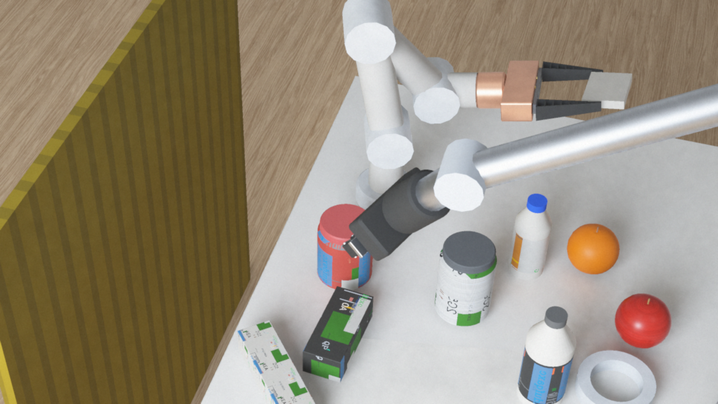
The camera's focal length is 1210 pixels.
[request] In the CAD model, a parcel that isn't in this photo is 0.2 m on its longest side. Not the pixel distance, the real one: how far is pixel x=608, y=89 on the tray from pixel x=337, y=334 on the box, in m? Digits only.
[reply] 0.6
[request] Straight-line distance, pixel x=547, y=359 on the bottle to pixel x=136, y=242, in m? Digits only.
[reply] 0.7
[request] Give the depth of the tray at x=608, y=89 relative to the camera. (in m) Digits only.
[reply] 1.9
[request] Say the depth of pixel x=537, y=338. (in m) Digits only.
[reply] 1.6
